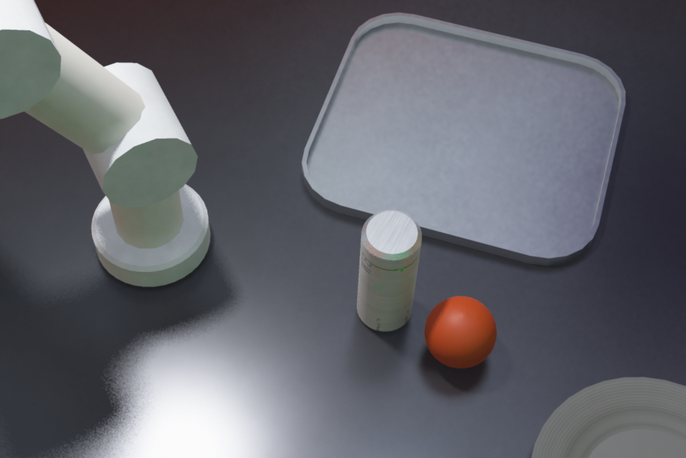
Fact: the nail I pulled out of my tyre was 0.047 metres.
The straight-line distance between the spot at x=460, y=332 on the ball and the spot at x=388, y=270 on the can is 0.091 metres.
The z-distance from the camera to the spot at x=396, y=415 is 1.025 metres.
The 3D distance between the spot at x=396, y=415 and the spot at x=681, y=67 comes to 0.549 metres.
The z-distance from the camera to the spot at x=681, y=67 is 1.275 metres.
